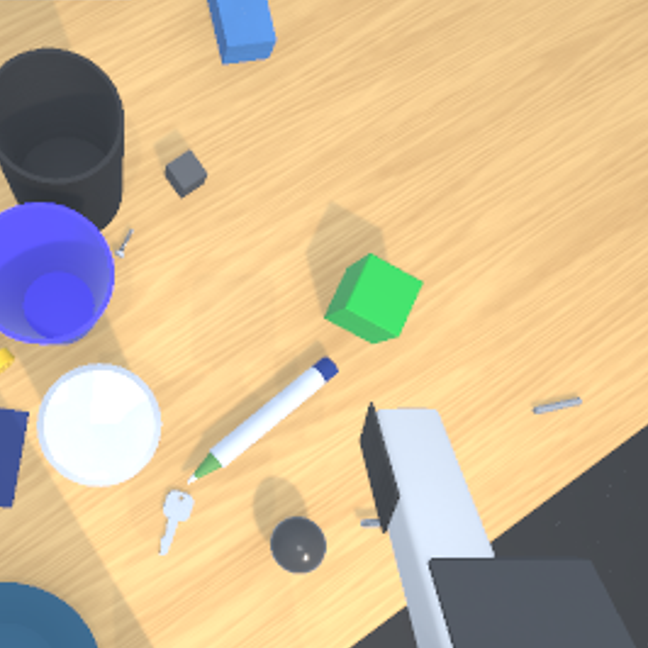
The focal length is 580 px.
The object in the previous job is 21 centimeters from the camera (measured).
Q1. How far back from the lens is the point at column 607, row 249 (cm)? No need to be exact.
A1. 57 centimeters.

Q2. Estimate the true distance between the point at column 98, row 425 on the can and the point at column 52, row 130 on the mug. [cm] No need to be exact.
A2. 24 centimeters.

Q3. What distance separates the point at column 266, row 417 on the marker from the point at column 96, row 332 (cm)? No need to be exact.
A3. 14 centimeters.

